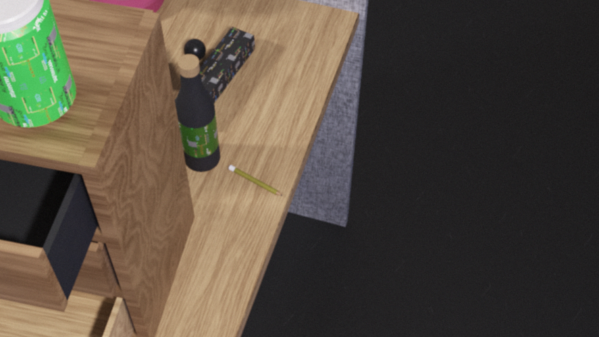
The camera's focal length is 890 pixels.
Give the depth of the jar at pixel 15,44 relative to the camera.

83.2 centimetres

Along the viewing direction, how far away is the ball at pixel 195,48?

155.2 centimetres

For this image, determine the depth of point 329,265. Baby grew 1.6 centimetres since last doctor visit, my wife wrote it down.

219.6 centimetres

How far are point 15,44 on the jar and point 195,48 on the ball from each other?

73.1 centimetres

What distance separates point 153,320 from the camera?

125 centimetres

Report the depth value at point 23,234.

102.1 centimetres

